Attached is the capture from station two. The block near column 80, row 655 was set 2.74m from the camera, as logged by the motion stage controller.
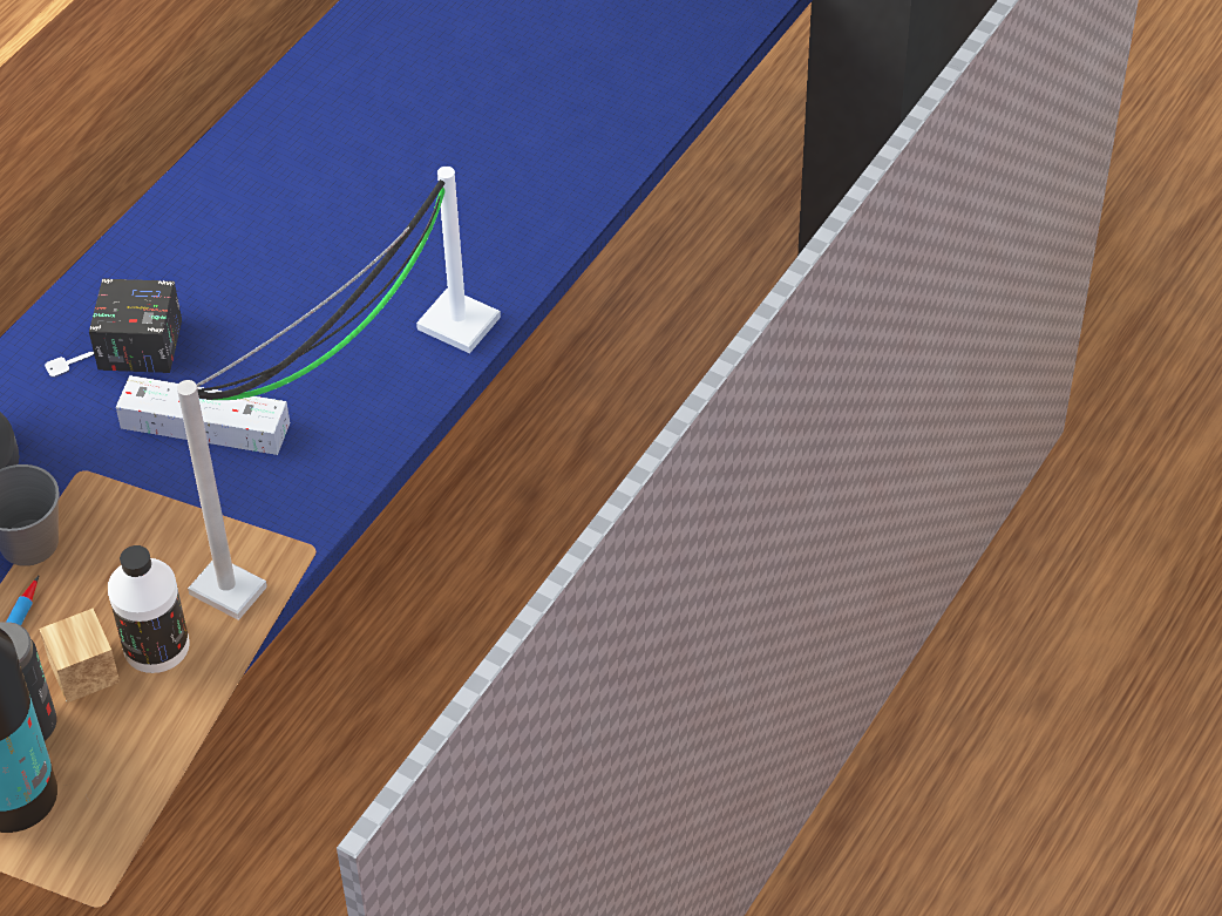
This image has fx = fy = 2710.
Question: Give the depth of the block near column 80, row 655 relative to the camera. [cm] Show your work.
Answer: Depth: about 274.0 cm, as given
No estimate is needed, so the answer is 274.0 cm.
